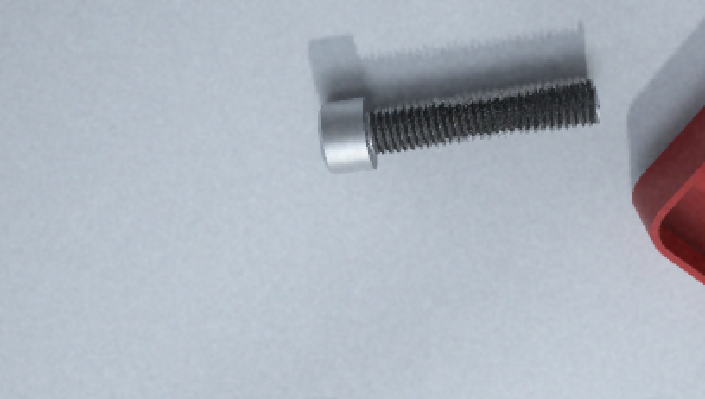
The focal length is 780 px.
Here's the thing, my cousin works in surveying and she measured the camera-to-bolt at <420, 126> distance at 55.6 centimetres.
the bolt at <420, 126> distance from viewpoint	55.6 centimetres
